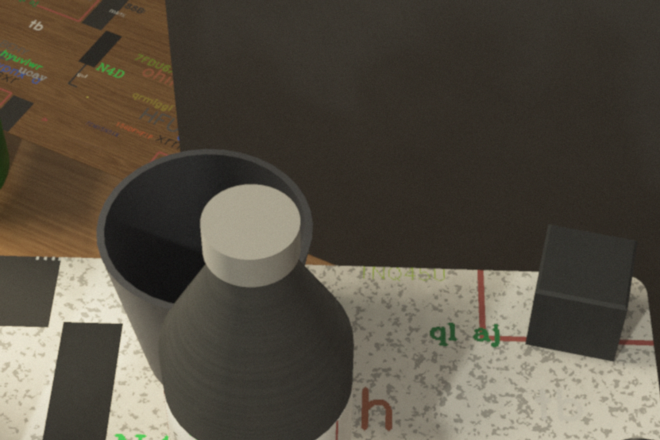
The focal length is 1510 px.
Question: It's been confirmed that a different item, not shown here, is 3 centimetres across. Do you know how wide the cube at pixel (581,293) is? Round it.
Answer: 4 centimetres

